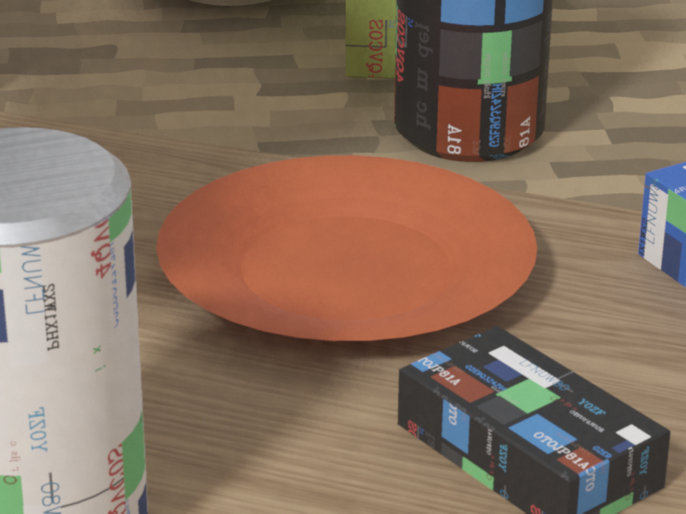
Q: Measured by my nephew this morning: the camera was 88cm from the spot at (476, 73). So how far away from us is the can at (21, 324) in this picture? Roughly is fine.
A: The depth is 58cm.
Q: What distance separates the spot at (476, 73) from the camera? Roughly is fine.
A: The depth is 88cm.
